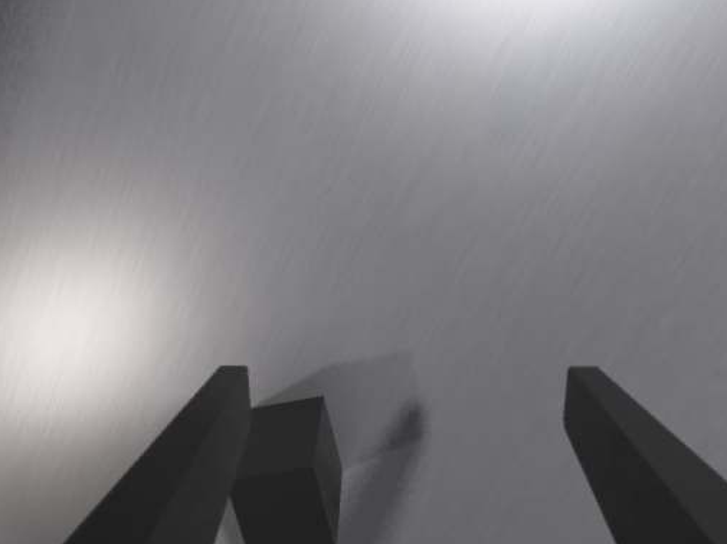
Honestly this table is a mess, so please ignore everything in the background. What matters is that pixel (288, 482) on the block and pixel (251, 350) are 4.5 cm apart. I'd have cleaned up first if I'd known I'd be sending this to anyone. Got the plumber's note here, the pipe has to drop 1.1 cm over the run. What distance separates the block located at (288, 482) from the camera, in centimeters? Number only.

17

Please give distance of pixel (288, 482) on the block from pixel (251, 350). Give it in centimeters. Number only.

4.5

